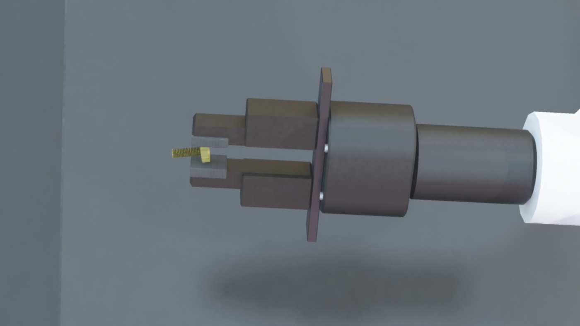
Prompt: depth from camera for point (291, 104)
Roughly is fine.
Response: Point (291, 104) is at a depth of 89 cm.

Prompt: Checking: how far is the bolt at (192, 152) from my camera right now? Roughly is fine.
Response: The camera is separated from the bolt at (192, 152) by 90 cm.

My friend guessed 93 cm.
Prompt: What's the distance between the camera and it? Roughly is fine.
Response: The bolt at (192, 152) sits 90 cm from the camera.

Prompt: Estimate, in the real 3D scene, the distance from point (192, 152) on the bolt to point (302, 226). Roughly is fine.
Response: The vector from point (192, 152) on the bolt to point (302, 226) has a length of 19 cm.

